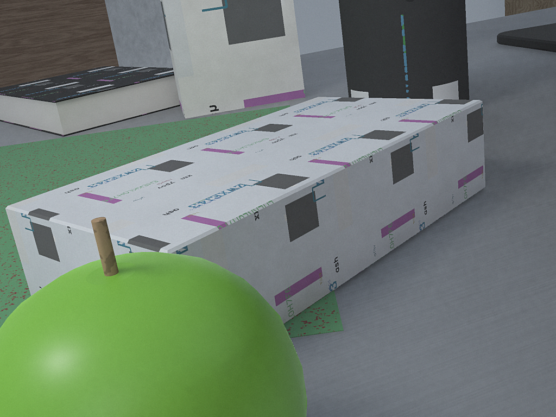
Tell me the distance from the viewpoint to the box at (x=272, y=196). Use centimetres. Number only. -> 19.5
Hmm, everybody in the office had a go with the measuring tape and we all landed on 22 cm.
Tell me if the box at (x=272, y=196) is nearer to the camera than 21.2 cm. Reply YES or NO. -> NO
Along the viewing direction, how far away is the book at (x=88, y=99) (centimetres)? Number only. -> 63.7
